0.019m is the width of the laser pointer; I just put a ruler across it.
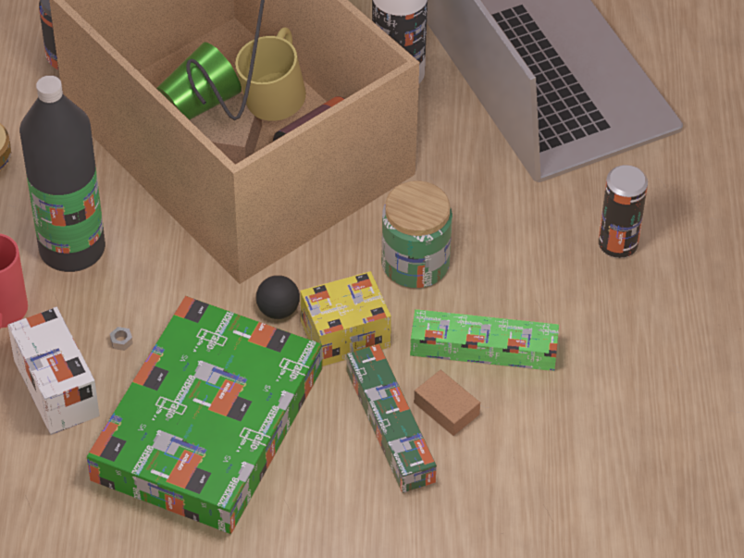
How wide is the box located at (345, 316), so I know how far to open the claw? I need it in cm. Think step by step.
Depth ~ 286.0 cm
Edges: (305, 330), (386, 307)
Size in pixels = sqrt((386 - 305)**2 + (330 - 307)**2) = 84 px
Focal length ~ 2270 px
Actual size = depth * size in pixels / focal length = 286.0 * 84 / 2270 = 10.6 cm
